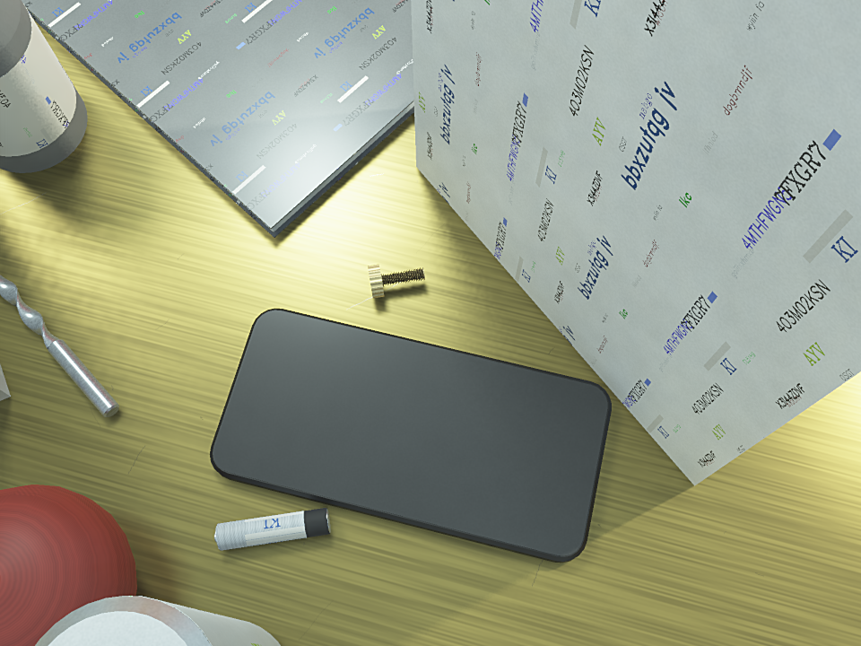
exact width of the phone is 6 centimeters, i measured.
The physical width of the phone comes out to 6 centimeters.
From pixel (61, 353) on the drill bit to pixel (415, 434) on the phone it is 12.3 centimeters.
